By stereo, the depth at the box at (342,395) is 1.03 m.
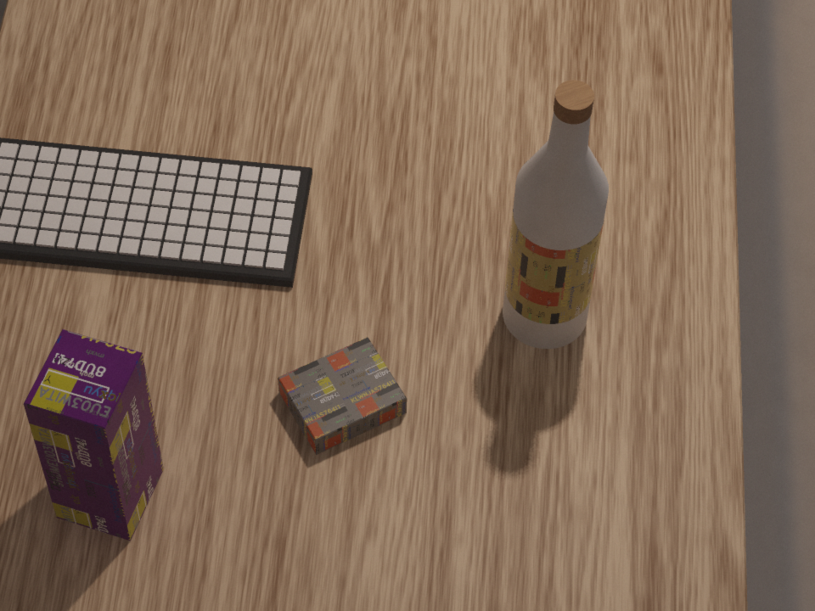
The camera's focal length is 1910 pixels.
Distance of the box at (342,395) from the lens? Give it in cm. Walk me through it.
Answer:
Distance = 103.0 cm (given)
Answer: 103.0 cm
